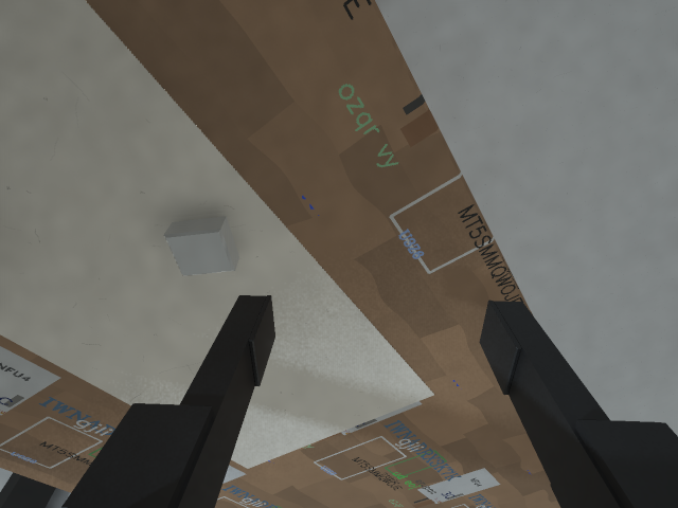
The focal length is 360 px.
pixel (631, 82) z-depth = 795 millimeters
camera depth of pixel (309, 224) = 227 millimeters
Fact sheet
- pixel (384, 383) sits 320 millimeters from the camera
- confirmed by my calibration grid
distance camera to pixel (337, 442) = 377 millimeters
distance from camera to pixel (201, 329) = 271 millimeters
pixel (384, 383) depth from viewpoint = 320 millimeters
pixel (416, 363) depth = 307 millimeters
